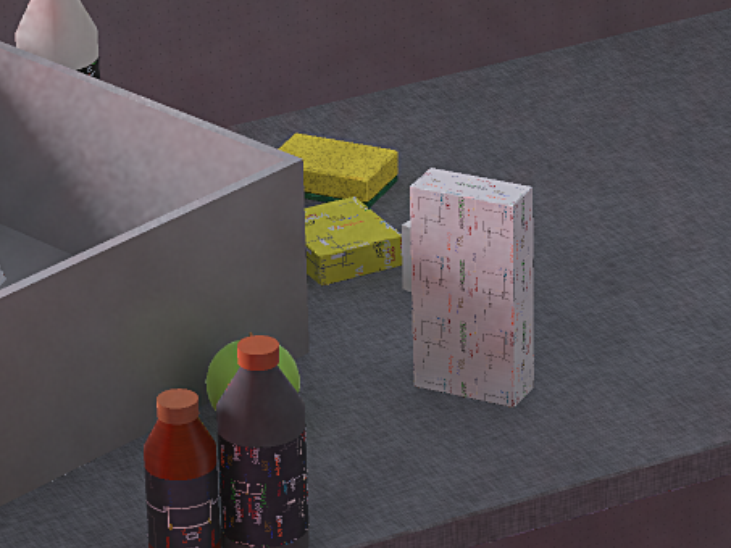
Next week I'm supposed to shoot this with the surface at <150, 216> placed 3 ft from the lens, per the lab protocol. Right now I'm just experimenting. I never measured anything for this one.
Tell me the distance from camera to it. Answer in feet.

About 11.4 ft

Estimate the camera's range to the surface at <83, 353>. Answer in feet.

About 10.5 ft

